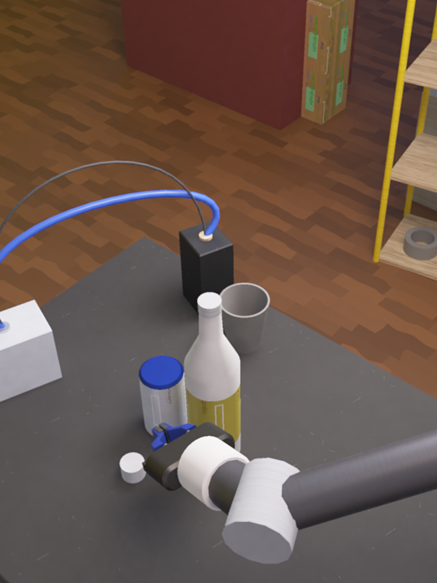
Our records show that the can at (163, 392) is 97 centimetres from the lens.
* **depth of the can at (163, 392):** 97 centimetres
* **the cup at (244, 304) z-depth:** 114.5 centimetres
